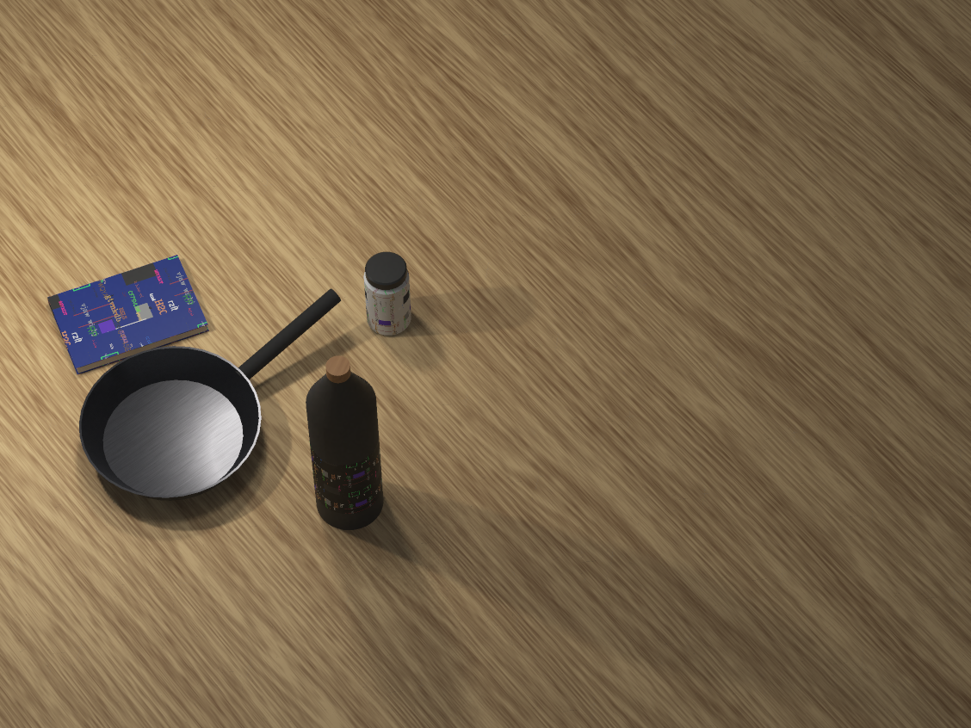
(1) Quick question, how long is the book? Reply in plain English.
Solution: The true length of the book, not its pixel size, is 0.6 ft.
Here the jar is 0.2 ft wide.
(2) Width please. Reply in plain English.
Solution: Width-wise, the jar comes in at 0.2 ft.
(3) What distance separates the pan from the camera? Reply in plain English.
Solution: The z-distance from the camera to the pan is 13.8 ft.
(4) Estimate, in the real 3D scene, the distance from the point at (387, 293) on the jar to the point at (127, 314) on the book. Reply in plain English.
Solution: The 3D distance between the point at (387, 293) on the jar and the point at (127, 314) on the book comes to 1.3 ft.
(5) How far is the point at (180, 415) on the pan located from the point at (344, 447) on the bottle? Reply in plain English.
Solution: Measured in 3D, the distance from the point at (180, 415) on the pan to the point at (344, 447) on the bottle is 1.2 ft.
